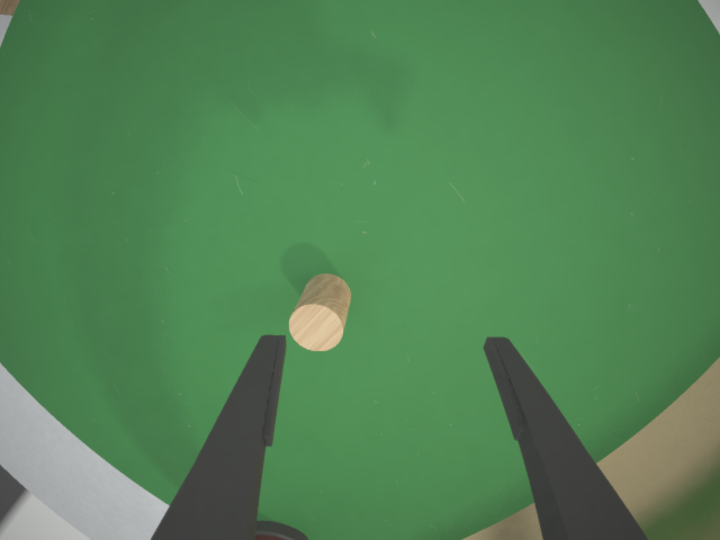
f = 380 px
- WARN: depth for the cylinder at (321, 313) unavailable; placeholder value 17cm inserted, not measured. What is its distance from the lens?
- 23.1cm
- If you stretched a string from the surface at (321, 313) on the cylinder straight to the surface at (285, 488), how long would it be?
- 27.6cm
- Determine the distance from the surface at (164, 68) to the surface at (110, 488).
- 283.5cm
